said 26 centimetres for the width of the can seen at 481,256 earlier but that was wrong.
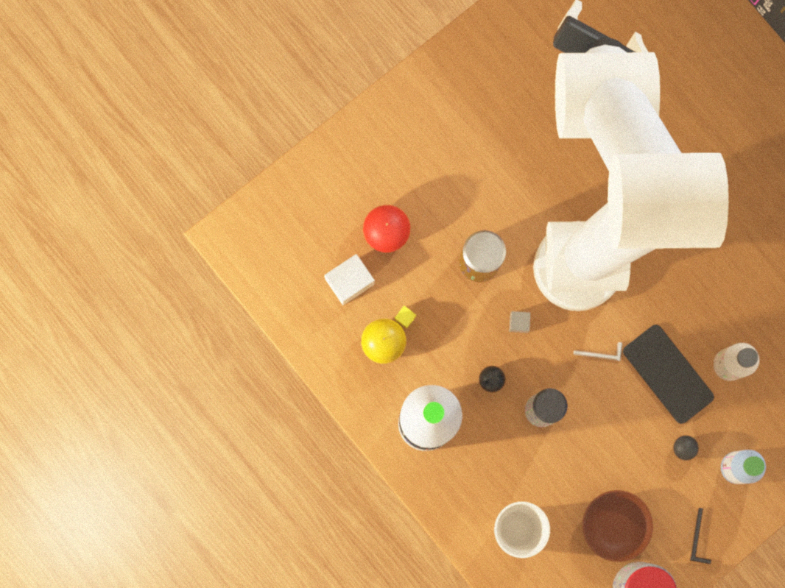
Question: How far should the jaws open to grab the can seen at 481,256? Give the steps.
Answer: Depth ≈ 249.8 cm
Edges: (463, 247), (500, 265)
Size in the image = √((500 - 463)² + (265 - 247)²) = 41 px
Focal length ≈ 1630 px
Real size = depth × size in the image / focal length = 249.8 × 41 / 1630 = 6.3 cm
